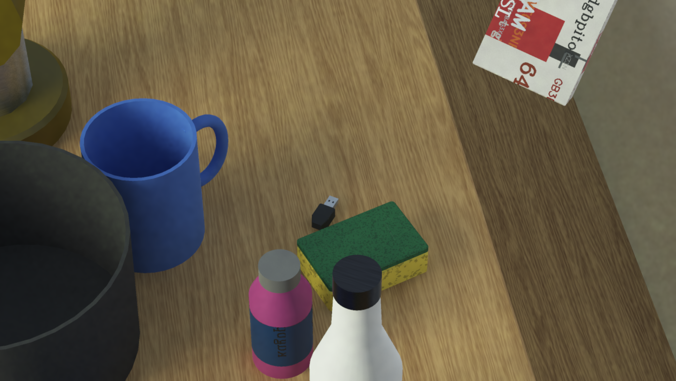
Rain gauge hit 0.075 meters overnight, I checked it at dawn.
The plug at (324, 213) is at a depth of 1.341 meters.
